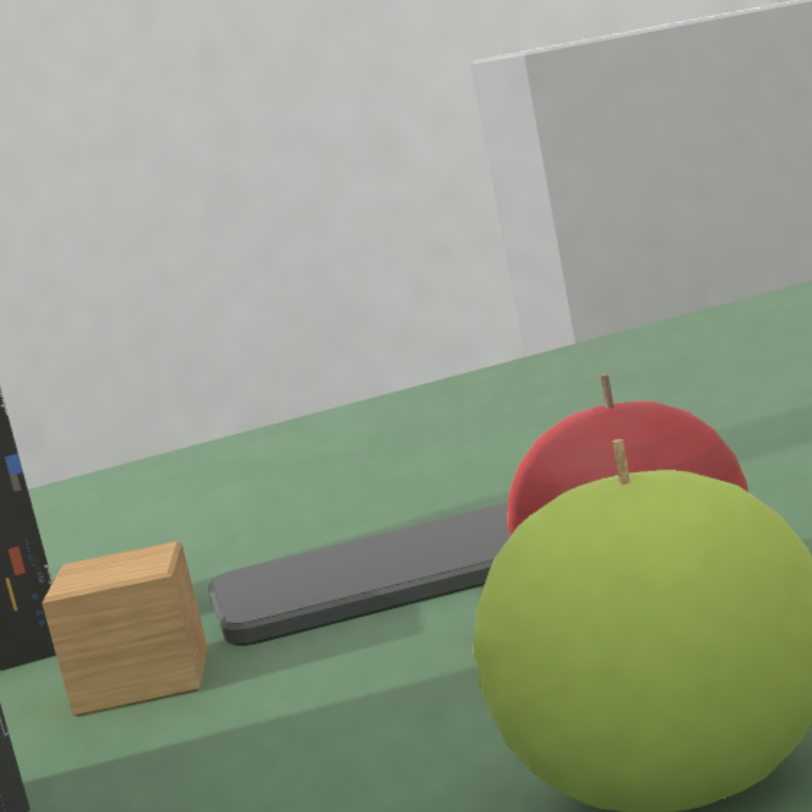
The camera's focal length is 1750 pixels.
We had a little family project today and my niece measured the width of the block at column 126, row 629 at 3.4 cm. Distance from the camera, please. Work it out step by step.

Real size: about 3.4 cm (given)
Edge pixels: (54, 644), (198, 613)
Size in pixels = sqrt((198 - 54)^2 + (644 - 613)^2) = 147 px
Depth = focal length * real size / size in pixels = 1750 * 3.4 / 147 = 40.5 cm
